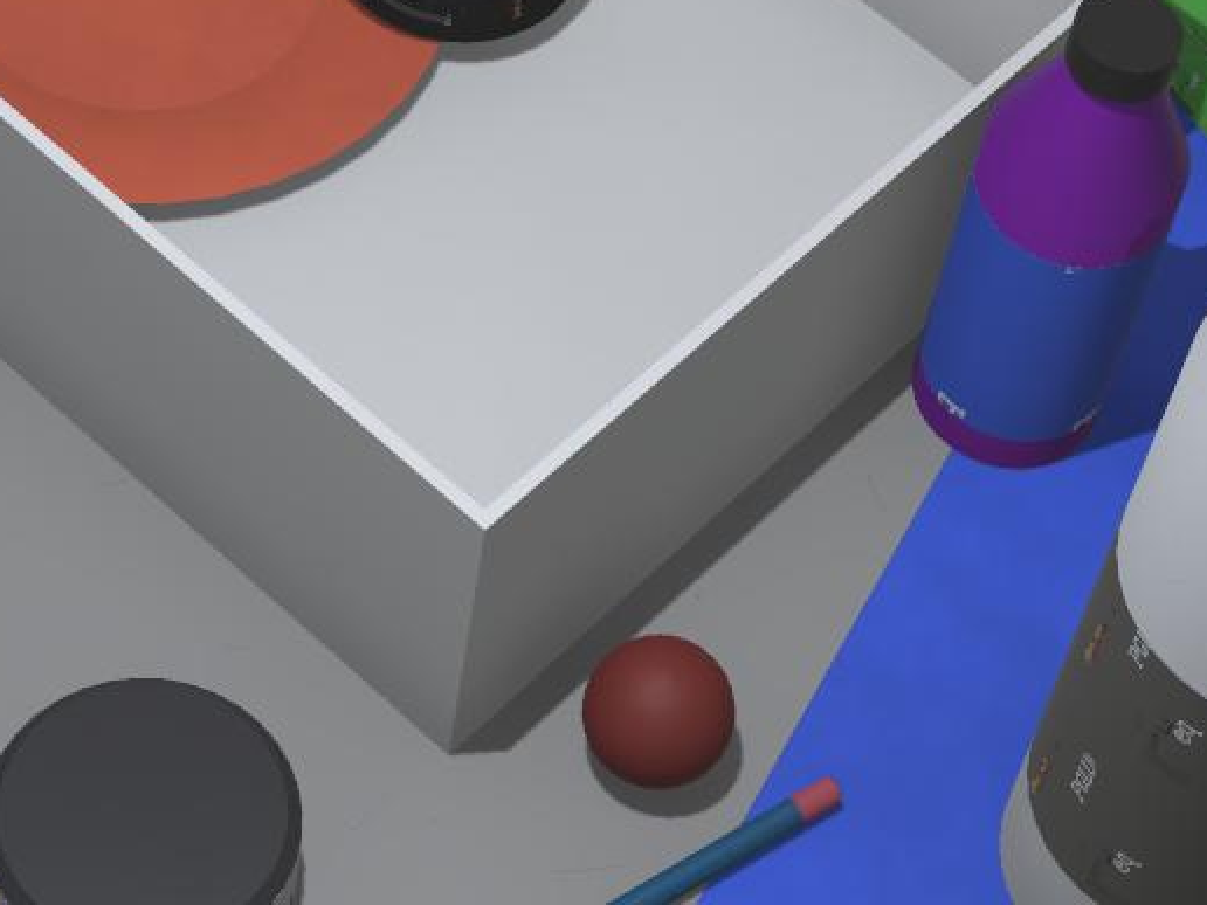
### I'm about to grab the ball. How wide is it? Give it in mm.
Looks like 42 mm.

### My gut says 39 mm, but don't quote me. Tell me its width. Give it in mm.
I'd put it at 42 mm.

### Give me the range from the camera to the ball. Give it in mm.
Estimated at 1074 mm.

